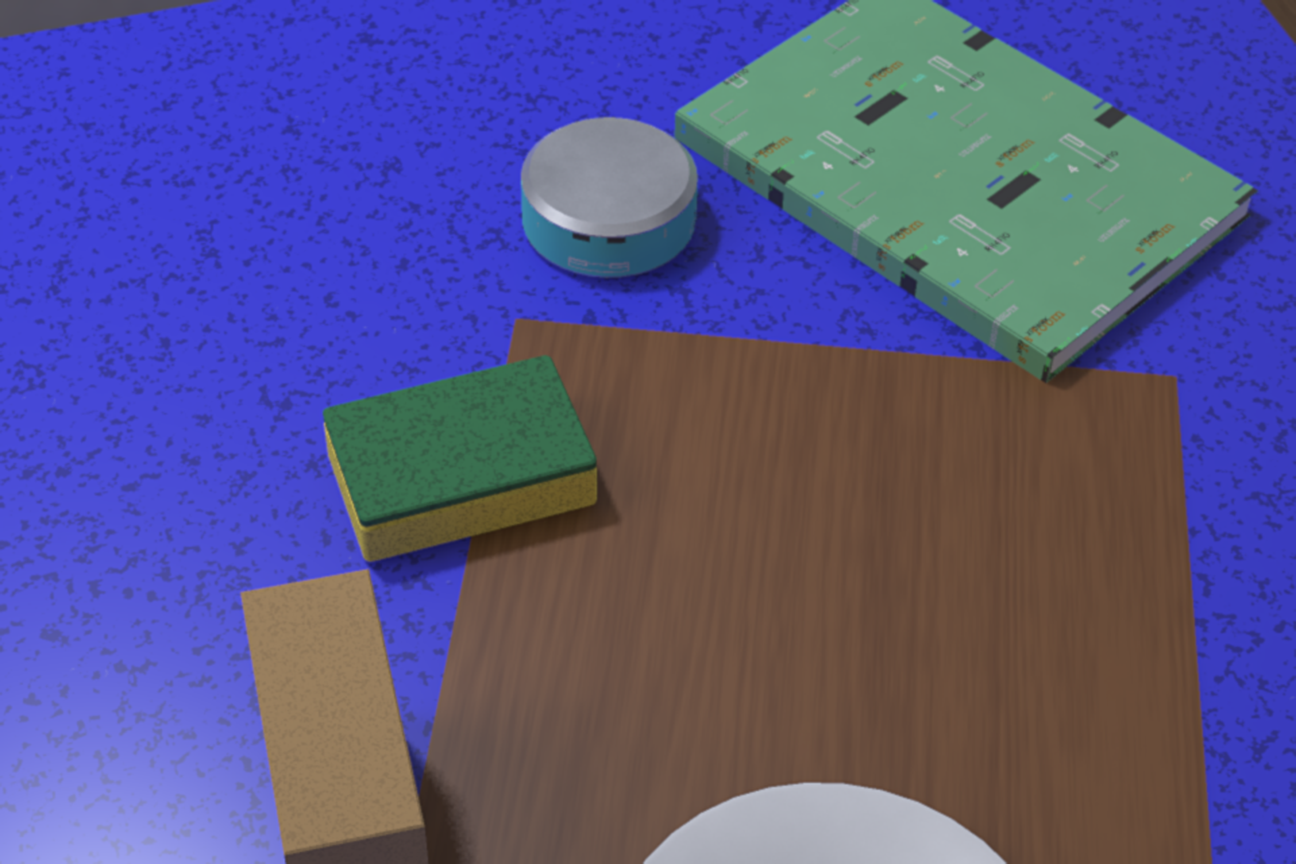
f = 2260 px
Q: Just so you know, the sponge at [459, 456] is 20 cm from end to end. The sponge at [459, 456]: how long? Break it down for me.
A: Physical span = 20.0 cm (your figure)
There's nothing to calculate: the length is 20.0 cm.
